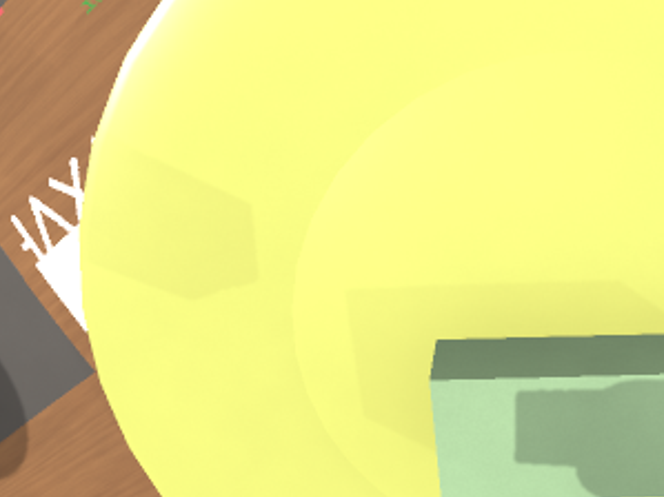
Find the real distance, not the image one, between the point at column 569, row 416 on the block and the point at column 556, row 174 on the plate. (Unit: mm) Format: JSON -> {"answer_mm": 56}
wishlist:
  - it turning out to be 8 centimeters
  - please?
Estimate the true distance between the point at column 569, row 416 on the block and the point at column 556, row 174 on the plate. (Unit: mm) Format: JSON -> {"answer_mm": 56}
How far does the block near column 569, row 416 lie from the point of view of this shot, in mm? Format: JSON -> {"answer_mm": 145}
